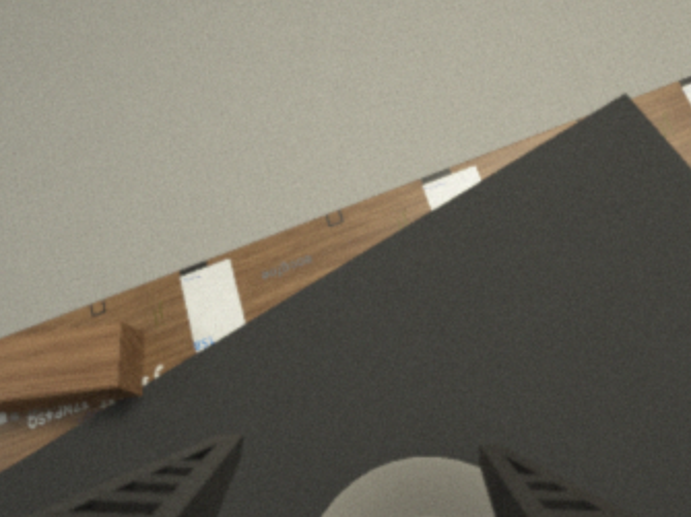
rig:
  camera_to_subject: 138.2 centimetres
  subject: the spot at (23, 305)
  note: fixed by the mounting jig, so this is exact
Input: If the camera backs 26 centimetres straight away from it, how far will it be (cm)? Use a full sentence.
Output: That would be 164.2 centimetres.
